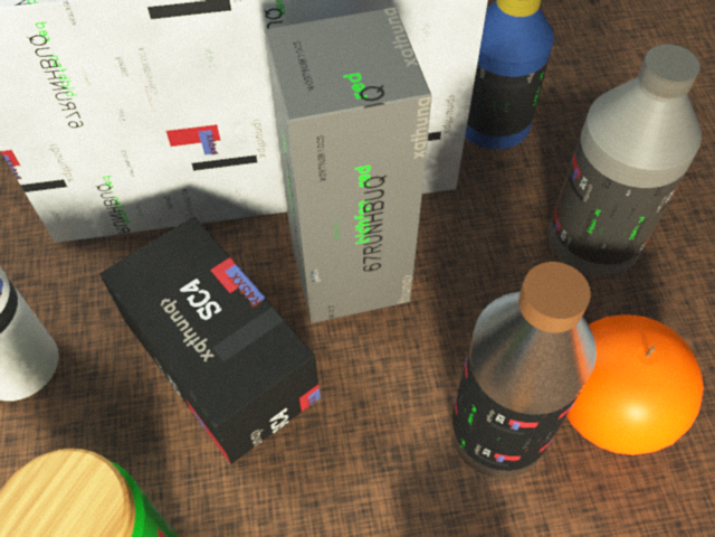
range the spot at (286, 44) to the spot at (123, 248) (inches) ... 10
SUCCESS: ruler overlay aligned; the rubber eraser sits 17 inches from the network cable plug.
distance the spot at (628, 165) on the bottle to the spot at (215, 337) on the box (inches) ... 11
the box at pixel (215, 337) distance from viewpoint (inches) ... 18
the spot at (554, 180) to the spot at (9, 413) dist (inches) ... 17
